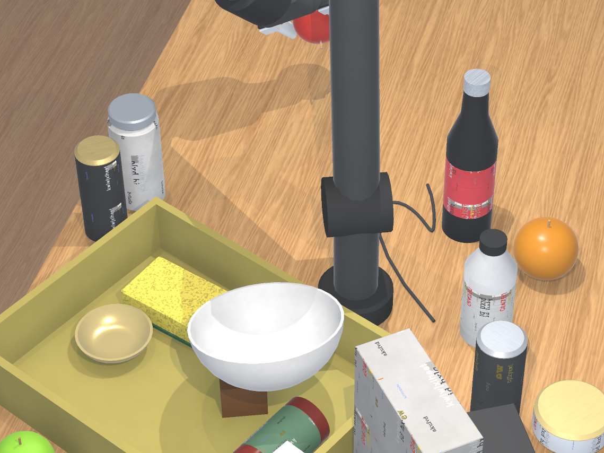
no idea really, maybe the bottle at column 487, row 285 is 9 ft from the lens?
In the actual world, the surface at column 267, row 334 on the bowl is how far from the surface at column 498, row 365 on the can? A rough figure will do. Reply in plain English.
Looks like 1 ft.
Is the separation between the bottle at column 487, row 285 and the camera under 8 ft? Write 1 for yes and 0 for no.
1
